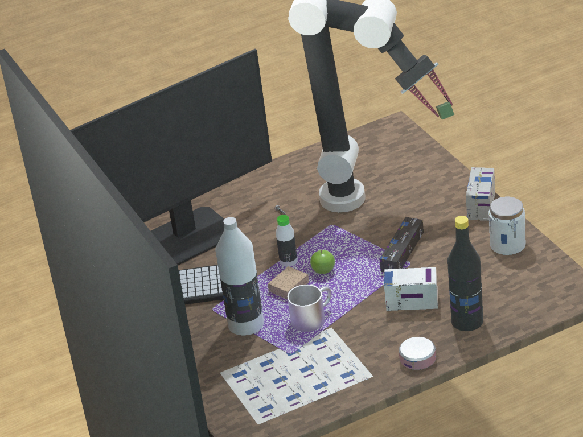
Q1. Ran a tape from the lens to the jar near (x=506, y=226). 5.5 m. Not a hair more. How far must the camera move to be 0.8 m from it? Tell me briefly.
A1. Going by the figure you gave, it's 4.7 m.

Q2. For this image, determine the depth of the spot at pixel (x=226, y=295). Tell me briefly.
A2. The camera is 5.3 m from the spot at pixel (x=226, y=295).

